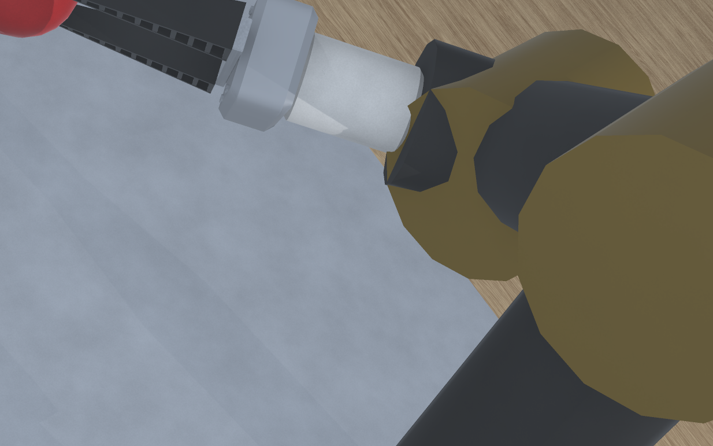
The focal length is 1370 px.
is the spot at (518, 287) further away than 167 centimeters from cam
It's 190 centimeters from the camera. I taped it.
yes

